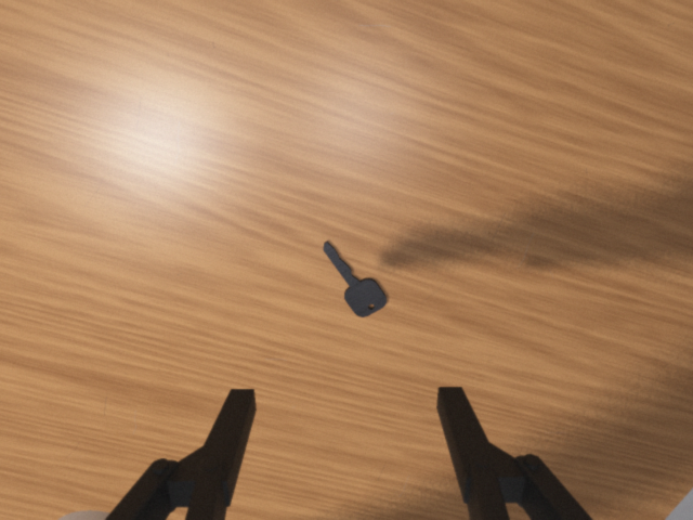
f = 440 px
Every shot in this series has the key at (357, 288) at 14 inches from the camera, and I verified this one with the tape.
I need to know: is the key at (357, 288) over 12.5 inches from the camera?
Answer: yes
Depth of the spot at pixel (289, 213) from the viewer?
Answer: 13.2 inches
